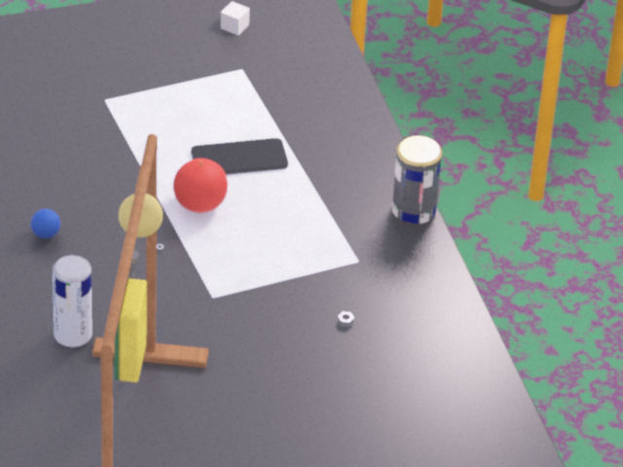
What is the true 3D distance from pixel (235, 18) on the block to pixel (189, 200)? 1.5 feet
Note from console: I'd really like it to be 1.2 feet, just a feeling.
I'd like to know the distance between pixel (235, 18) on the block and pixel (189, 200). 1.5 feet
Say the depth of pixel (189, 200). 13.6 feet
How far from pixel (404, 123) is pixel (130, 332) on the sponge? 6.4 feet
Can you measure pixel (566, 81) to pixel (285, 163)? 4.3 feet
